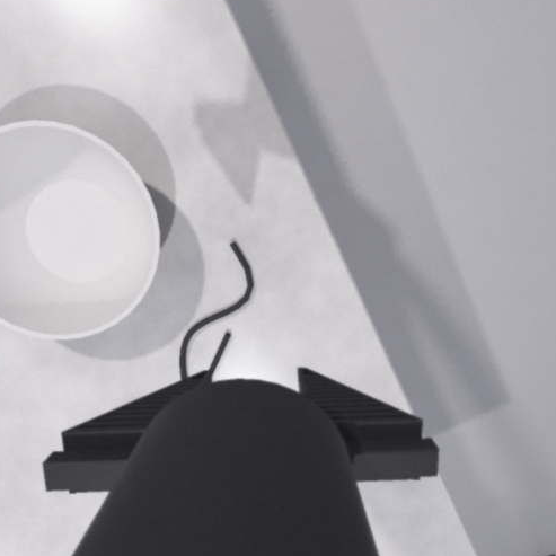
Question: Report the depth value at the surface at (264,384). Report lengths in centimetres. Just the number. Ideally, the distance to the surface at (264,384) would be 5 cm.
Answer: 9.1

